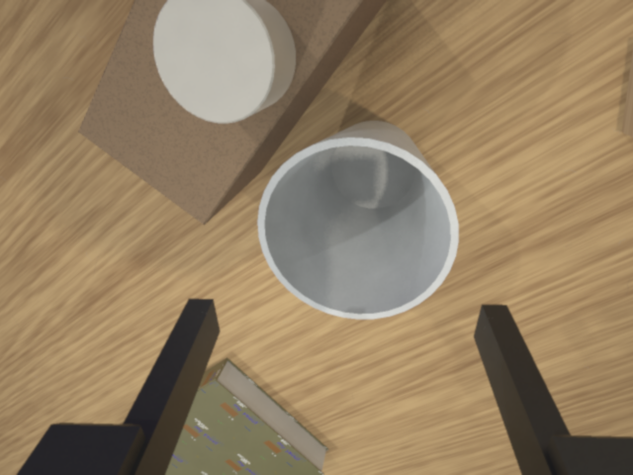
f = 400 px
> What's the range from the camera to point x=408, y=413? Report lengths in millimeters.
Close to 344 mm.
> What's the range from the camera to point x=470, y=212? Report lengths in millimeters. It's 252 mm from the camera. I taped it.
The camera is 252 mm from point x=470, y=212.
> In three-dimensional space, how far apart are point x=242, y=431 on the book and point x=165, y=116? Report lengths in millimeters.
Straight line: 289 mm.
